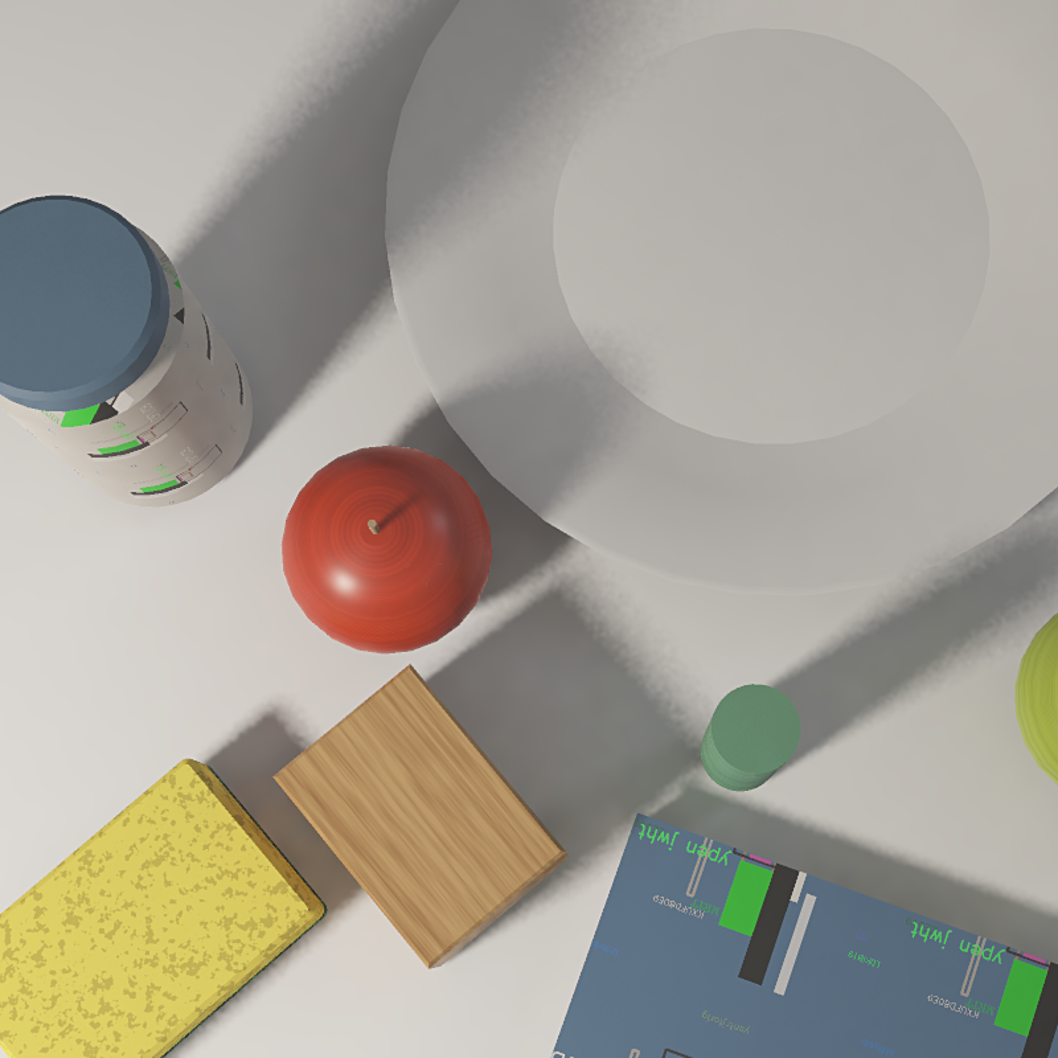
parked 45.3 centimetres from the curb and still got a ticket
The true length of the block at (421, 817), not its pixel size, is 7.5 centimetres.
